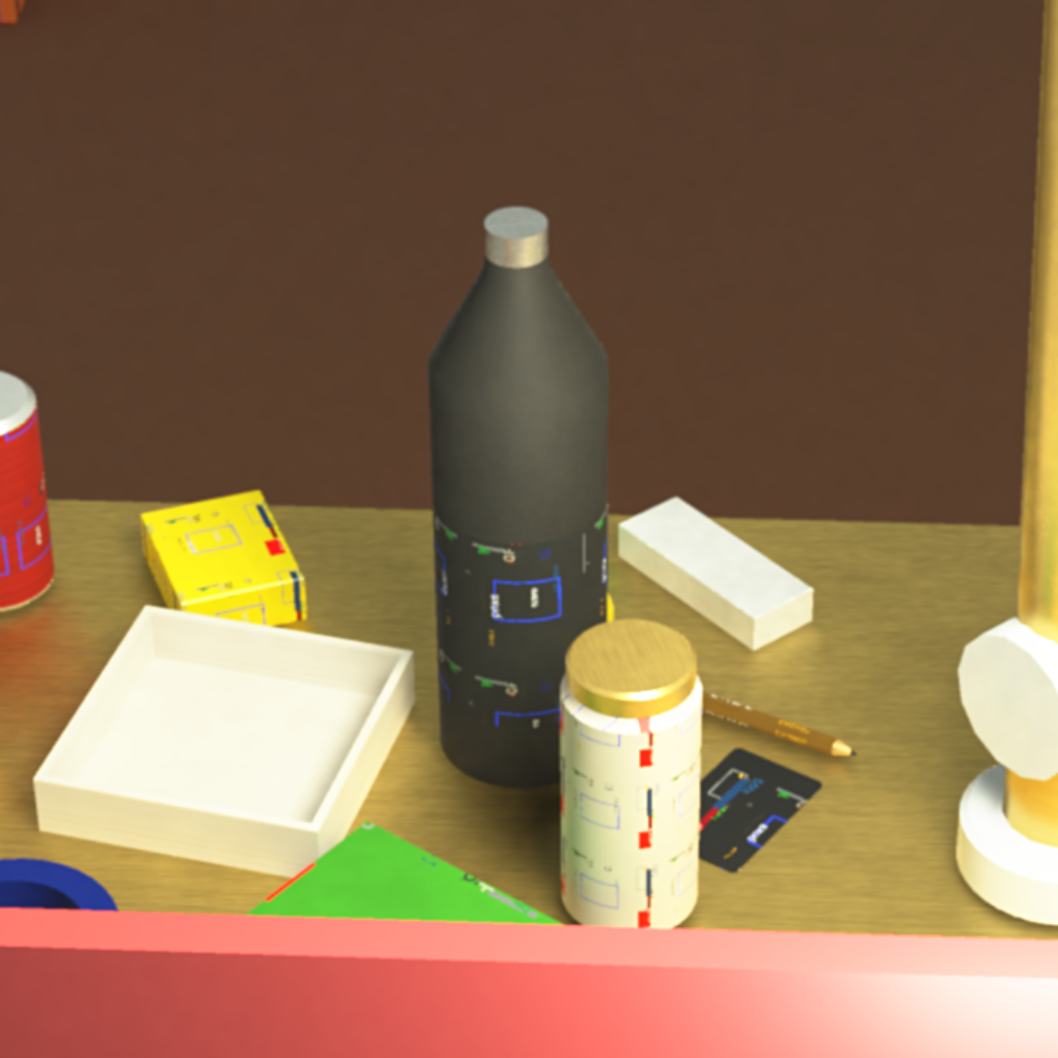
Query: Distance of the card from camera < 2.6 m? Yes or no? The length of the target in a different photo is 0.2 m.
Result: Yes
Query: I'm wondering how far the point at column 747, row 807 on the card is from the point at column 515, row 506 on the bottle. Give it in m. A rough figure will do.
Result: My estimate is 0.2 m.
